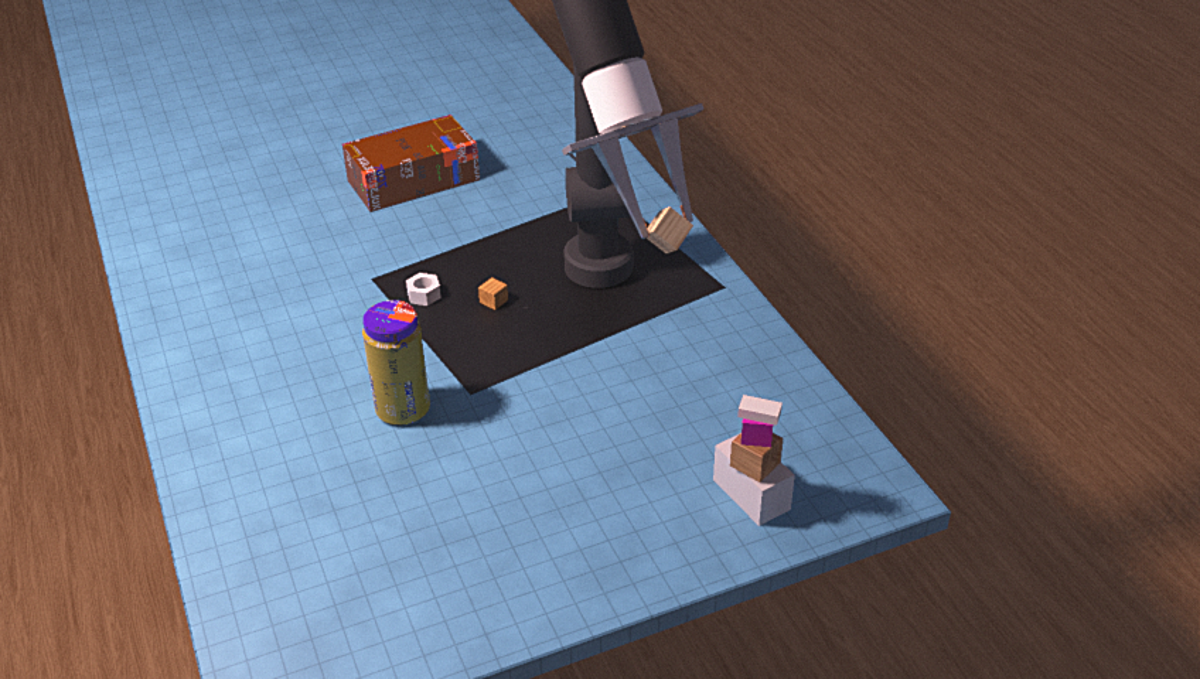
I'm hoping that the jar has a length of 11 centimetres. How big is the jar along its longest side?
14 centimetres

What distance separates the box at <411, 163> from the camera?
182 centimetres

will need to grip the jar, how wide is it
6 centimetres

